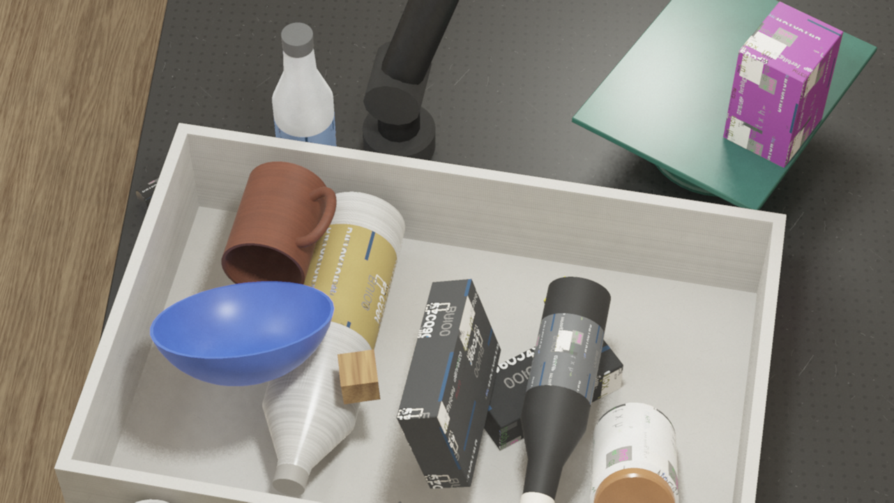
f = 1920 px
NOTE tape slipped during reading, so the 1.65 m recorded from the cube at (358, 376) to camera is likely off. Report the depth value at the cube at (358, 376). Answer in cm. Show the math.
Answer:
Actual size ≈ 3.3 cm
Opposite edges: (340, 379), (376, 374)
Size in pixels = √((376 - 340)² + (379 - 374)²) = 36 px
Depth = focal length × actual size / size in pixels = 1920 × 3.3 / 36 = 176.0 cm
